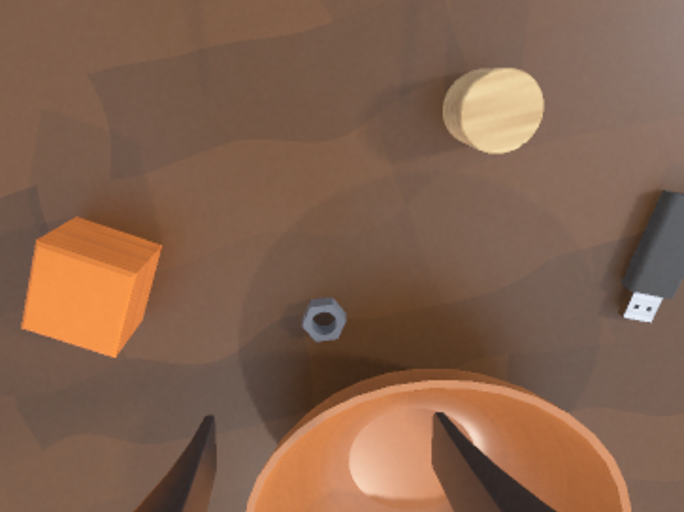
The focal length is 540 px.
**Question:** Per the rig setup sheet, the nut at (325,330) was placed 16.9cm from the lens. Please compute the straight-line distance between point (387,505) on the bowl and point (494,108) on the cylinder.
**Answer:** I get 14cm.

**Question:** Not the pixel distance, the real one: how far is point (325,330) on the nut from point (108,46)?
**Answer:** It comes to 10.3cm.

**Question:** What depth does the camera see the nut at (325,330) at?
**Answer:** It's 16.9cm away.

